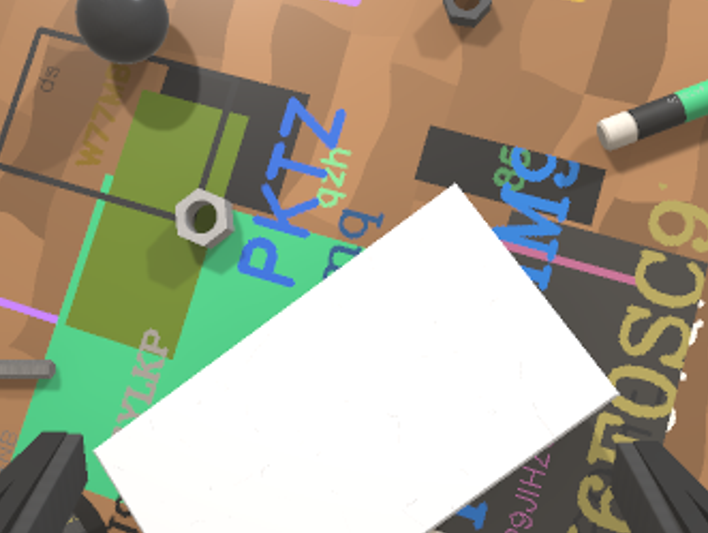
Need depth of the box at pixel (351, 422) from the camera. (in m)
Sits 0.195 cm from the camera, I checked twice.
About 0.195 metres, going by the photo. Is 0.195 cm a typo?
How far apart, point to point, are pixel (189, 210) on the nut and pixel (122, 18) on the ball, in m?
0.074 metres
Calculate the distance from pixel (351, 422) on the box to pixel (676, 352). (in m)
0.138 metres
